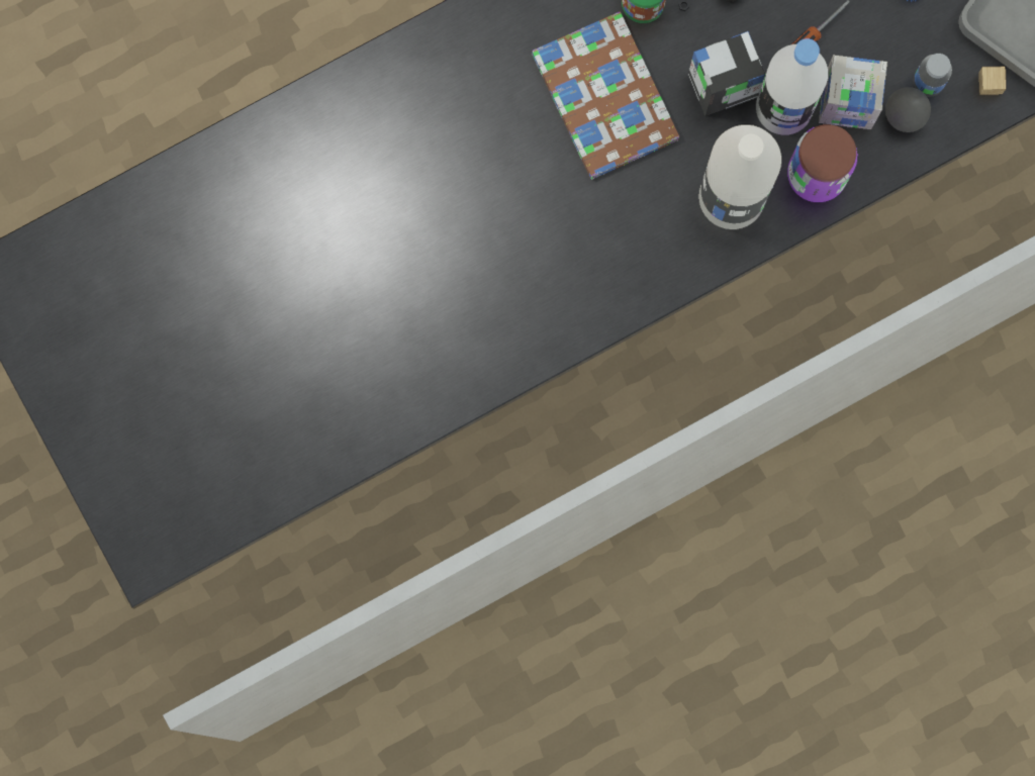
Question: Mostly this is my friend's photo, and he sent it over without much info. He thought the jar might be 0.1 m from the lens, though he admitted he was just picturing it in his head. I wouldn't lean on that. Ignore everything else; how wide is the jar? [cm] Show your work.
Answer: Depth ≈ 376.1 cm
Opposite edges: (795, 149), (849, 176)
Apparent size = sqrt((849 - 795)^2 + (176 - 149)^2) = 60 px
Focal length ≈ 2930 px
True size = depth * apparent size / focal length = 376.1 * 60 / 2930 = 7.7 cm
